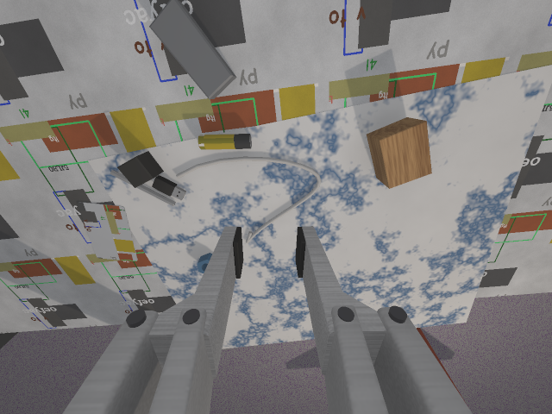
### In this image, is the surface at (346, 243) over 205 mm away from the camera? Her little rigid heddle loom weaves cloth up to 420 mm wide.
Yes

